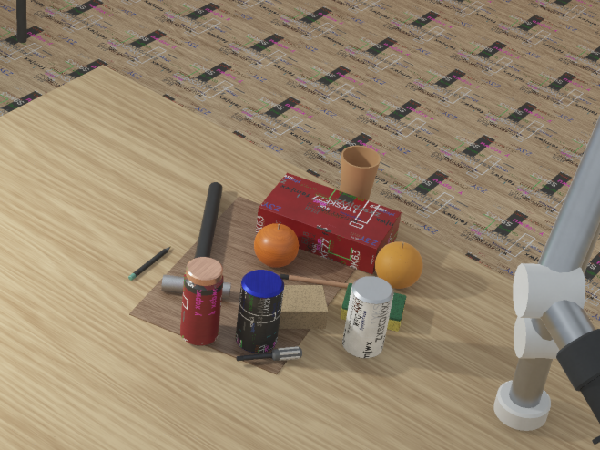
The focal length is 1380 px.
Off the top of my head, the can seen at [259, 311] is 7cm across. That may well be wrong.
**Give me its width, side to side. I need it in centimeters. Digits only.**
6

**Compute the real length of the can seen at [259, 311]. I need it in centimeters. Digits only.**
13

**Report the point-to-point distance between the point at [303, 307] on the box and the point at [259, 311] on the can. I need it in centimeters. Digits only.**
12

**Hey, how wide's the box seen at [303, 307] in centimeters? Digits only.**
7

